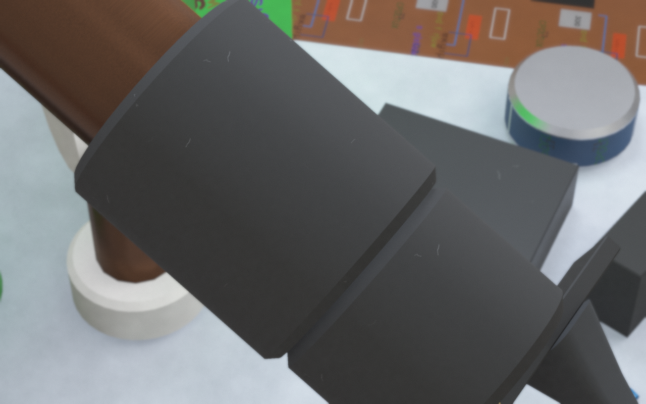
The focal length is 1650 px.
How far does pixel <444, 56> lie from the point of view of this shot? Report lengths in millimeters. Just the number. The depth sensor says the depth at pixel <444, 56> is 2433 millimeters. 2433
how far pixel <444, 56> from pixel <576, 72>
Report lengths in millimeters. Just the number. 1300
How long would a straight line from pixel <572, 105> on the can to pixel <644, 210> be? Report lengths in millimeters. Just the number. 122
